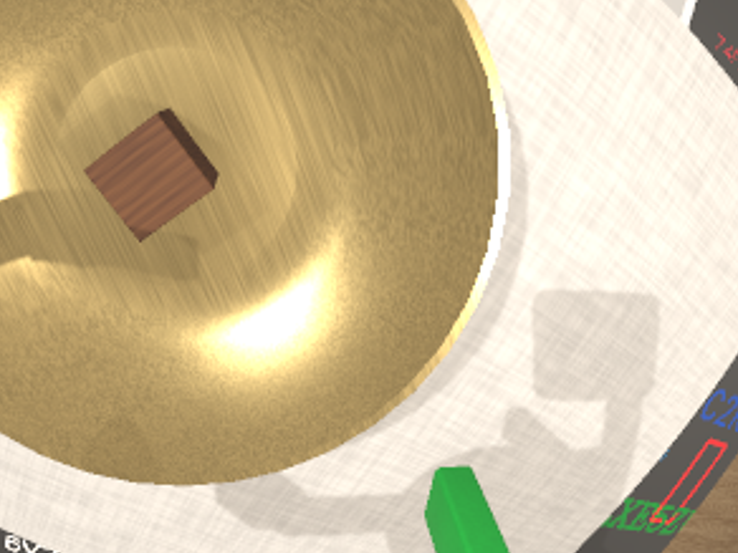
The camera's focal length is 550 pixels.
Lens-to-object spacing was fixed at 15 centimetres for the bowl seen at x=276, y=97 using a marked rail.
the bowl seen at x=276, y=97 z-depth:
15 centimetres
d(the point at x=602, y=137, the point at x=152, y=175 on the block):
15 centimetres
